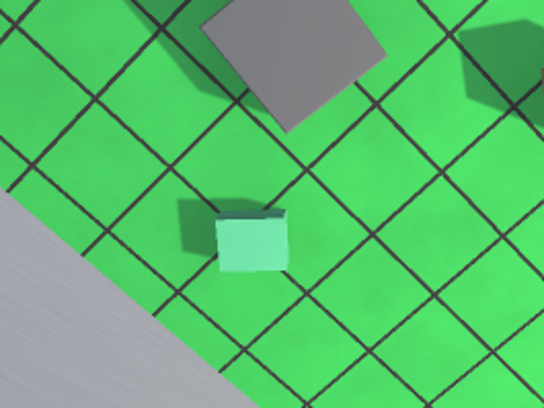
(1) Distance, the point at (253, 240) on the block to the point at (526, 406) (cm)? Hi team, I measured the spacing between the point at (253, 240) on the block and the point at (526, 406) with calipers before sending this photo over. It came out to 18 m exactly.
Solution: About 18 cm, going by the photo. Is 18 m a typo?
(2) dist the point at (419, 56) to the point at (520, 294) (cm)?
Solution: ~14 cm.
